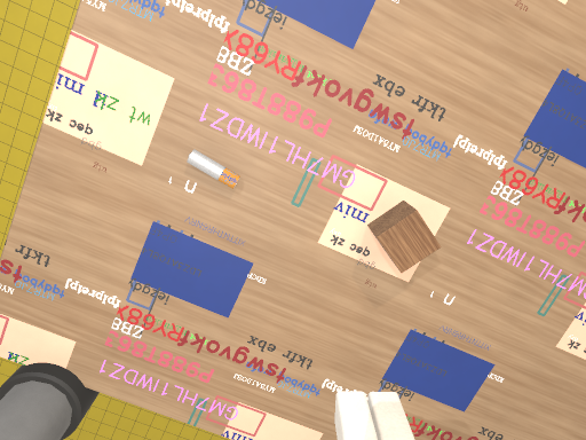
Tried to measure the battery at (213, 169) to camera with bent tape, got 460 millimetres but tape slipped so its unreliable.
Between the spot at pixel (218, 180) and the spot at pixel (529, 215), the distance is 317 millimetres.
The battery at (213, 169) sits 392 millimetres from the camera.
